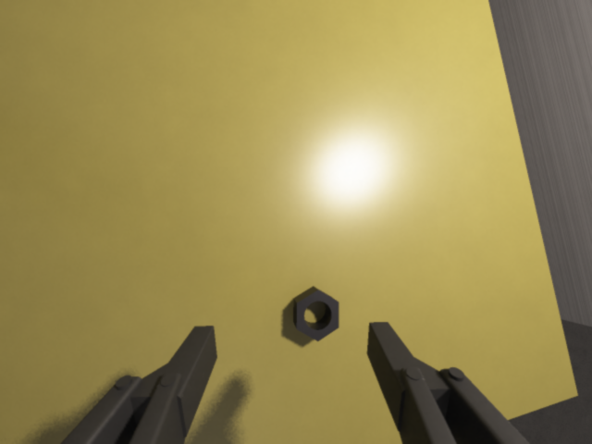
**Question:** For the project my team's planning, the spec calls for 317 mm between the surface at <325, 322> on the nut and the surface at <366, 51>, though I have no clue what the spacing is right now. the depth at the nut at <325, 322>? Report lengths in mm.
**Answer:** 219 mm

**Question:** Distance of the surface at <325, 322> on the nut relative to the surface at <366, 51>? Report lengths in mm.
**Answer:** 291 mm

